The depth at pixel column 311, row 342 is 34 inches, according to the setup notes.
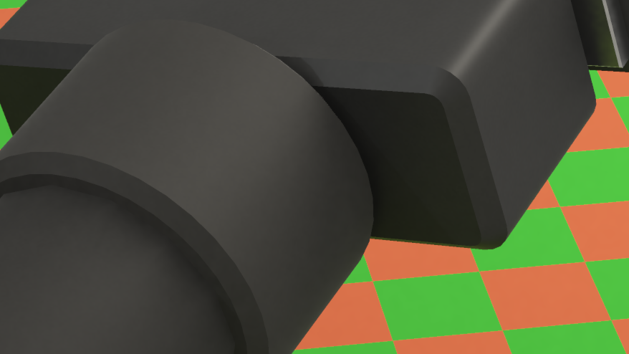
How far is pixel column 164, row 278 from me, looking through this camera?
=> about 22.7 inches
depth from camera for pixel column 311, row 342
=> 34 inches
